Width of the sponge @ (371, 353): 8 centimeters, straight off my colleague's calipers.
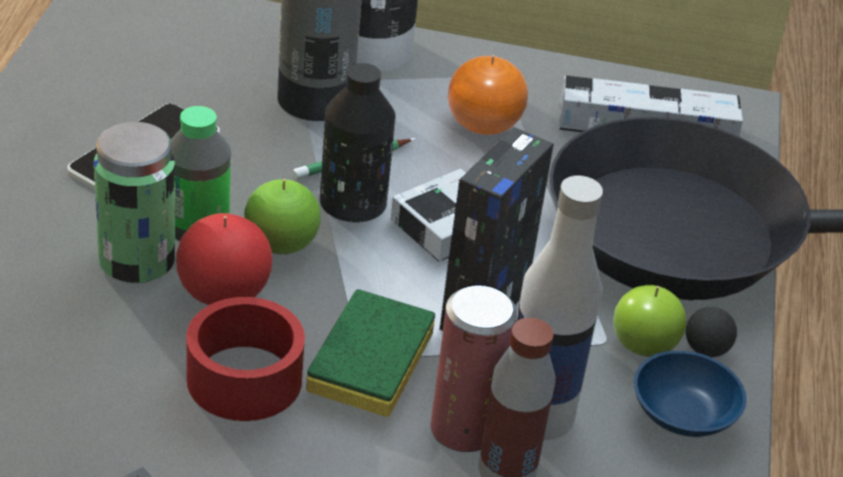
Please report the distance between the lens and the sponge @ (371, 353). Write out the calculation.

True size ≈ 8.0 cm (your figure)
Edges: (331, 331), (411, 373)
Apparent size = √((411 - 331)² + (373 - 331)²) = 90 px
Focal length ≈ 1630 px
Depth = focal length · true size / apparent size = 1630 · 8.0 / 90 = 144.9 cm
